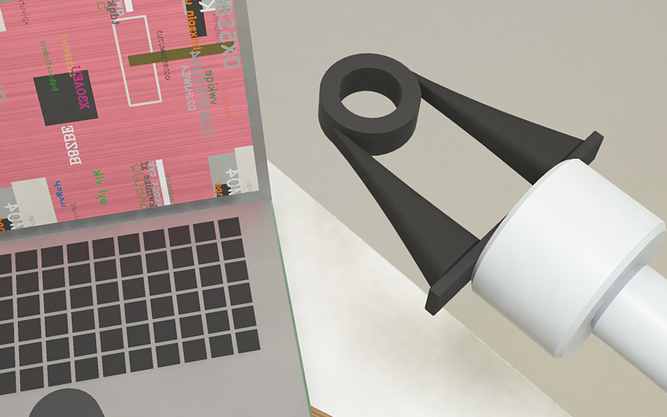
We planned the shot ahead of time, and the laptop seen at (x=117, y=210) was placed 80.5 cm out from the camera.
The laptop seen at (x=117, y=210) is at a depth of 80.5 cm.
